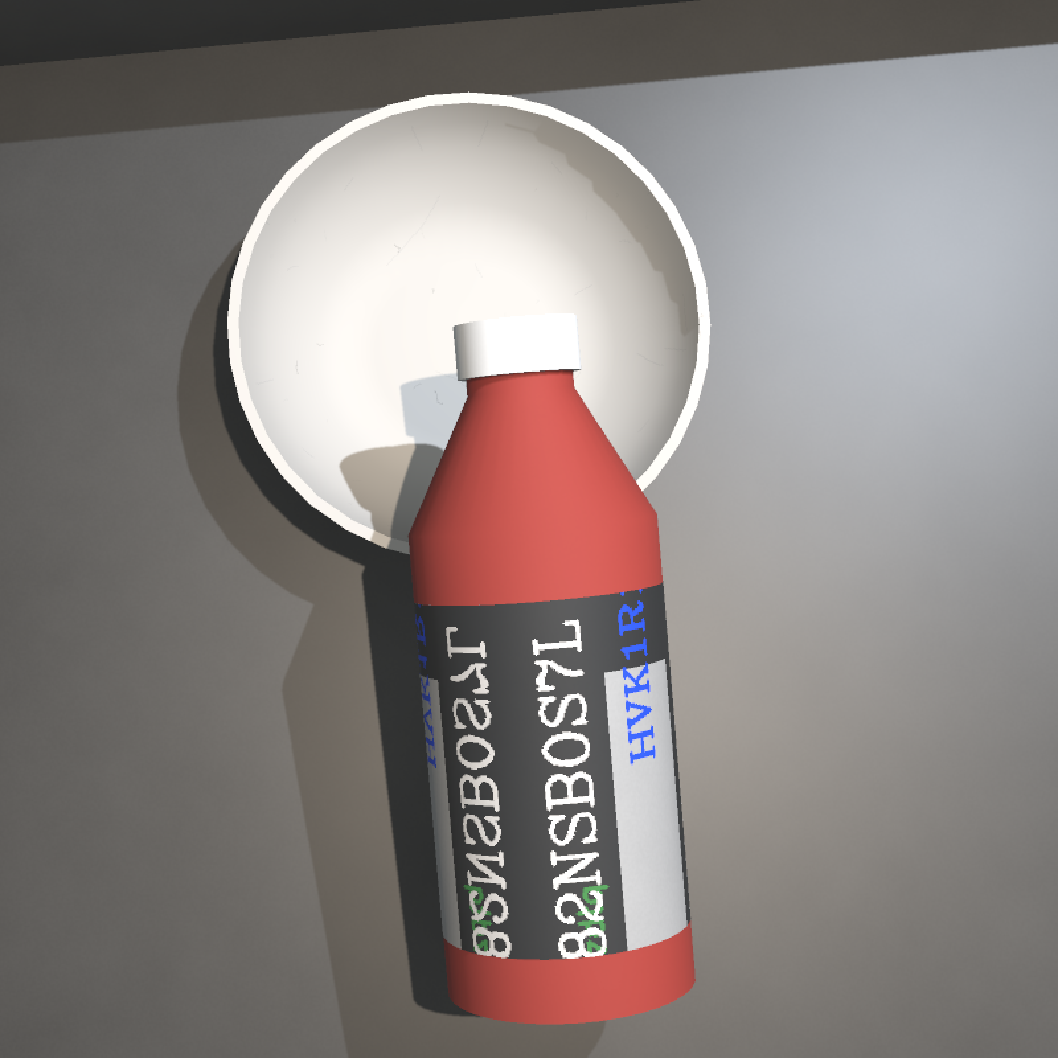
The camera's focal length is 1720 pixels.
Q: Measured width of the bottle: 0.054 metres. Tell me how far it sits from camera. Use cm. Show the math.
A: Physical size ~ 5.4 cm (as stated)
Edge pixels: (421, 680), (668, 659)
Size in pixels = sqrt((668 - 421)**2 + (680 - 659)**2) = 248 px
Depth = focal length * physical size / size in pixels = 1720 * 5.4 / 248 = 37.5 cm
